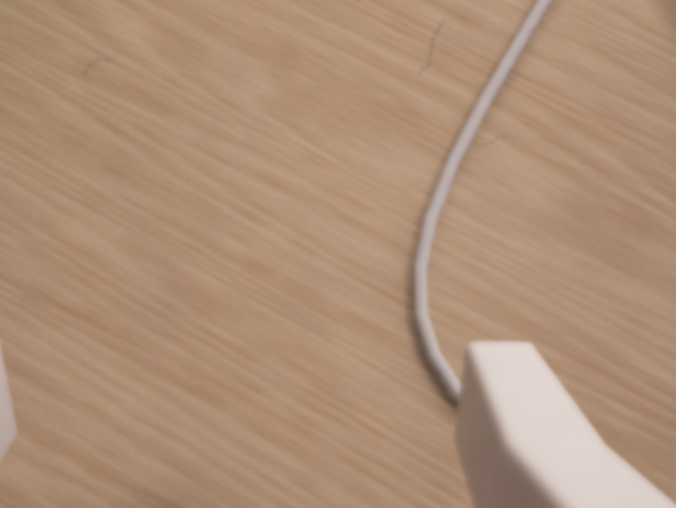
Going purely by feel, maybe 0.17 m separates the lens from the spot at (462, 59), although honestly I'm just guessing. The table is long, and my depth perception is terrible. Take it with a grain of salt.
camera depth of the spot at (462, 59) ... 0.19 m
